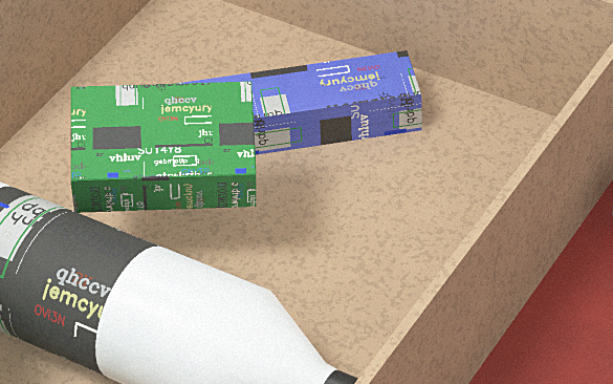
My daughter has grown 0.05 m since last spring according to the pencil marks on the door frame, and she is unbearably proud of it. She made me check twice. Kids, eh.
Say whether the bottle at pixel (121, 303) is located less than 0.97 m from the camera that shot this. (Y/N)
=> N
